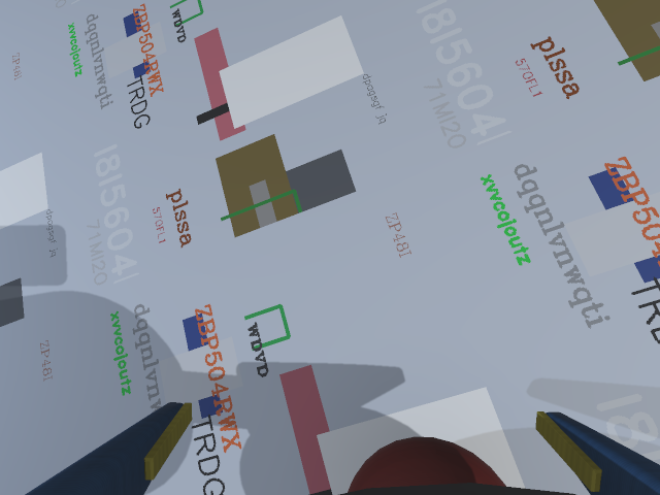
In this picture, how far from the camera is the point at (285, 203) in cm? 18.8
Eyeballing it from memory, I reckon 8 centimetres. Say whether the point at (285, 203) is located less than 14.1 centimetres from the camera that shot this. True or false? False
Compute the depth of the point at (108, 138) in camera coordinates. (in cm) 22.1
